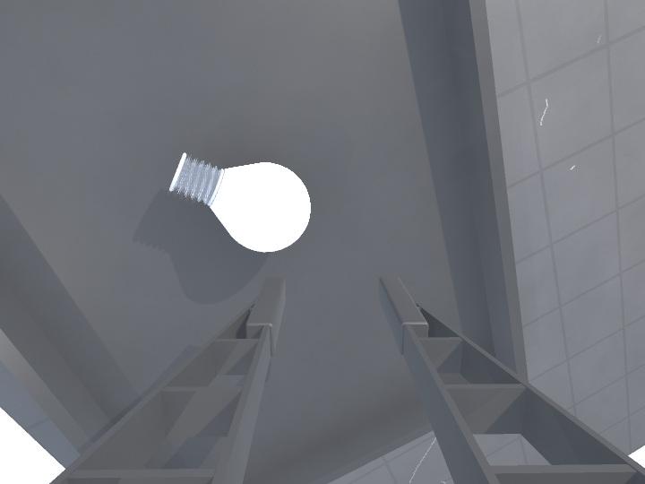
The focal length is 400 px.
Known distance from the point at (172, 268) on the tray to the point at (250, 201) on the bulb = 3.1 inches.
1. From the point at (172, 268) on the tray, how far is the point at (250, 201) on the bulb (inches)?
3.1
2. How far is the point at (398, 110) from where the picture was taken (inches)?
9.5
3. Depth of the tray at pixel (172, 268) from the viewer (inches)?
9.3
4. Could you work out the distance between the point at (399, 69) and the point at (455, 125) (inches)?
2.1
